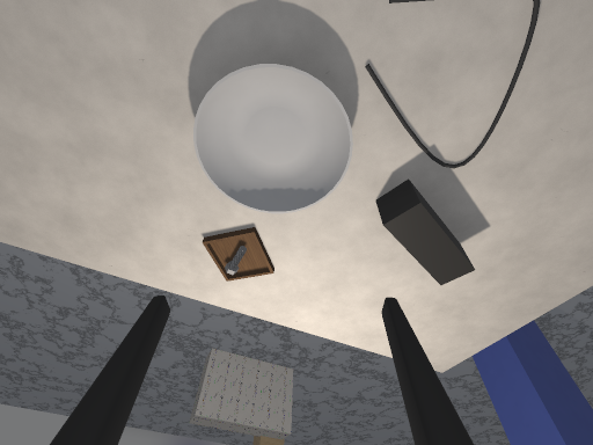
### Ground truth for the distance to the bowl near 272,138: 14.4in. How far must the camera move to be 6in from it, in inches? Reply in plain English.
That would be 8.4in.

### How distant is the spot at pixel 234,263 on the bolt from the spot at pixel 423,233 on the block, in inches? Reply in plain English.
I get 11in.

